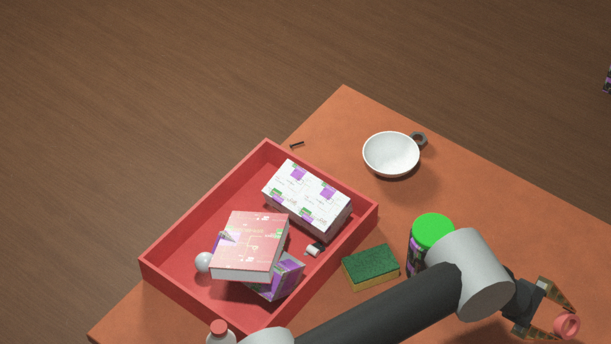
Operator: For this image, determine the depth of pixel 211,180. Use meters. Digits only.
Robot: 2.92
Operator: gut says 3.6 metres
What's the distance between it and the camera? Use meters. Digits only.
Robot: 2.92
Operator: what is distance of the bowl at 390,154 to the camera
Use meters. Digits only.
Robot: 2.15
